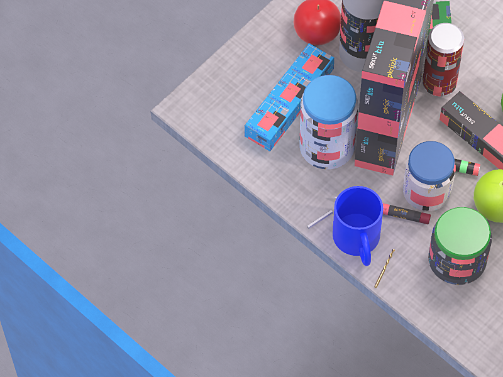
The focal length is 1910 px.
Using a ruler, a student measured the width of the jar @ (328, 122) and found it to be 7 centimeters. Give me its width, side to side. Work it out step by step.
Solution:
Actual size: about 7.0 cm (from the question)
Answer: 7.0 cm
